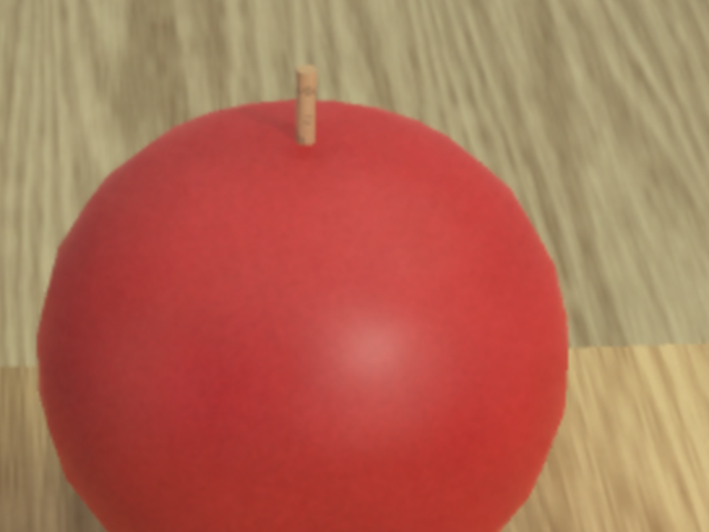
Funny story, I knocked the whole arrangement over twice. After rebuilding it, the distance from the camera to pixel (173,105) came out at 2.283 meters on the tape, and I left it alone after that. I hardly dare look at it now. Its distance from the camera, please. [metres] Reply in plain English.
2.283 meters, as you mentioned.
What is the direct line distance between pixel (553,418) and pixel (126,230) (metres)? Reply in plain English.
It comes to 0.061 meters.
